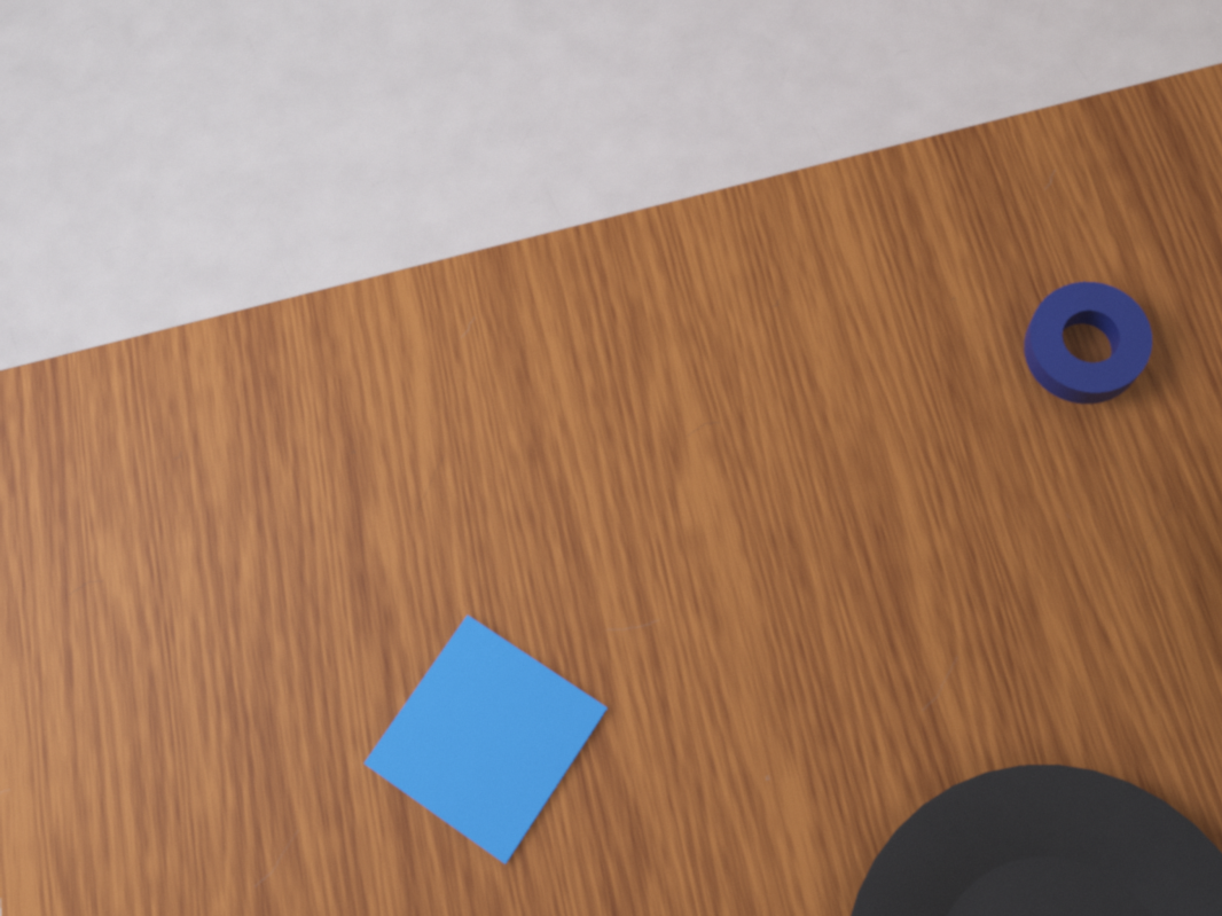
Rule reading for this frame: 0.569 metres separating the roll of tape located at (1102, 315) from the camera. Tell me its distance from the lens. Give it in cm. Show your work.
Depth = 56.9 cm (from the question)
So the depth is 56.9 cm.
